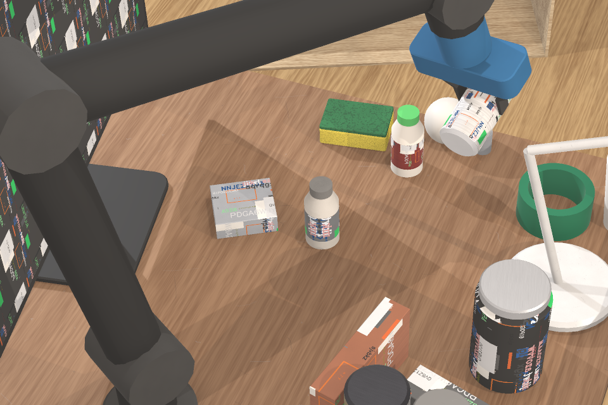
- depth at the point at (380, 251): 177.8 cm
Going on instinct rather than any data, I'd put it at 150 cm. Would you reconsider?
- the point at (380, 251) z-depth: 177.8 cm
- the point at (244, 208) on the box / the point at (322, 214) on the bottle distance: 12.3 cm
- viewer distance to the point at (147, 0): 343 cm
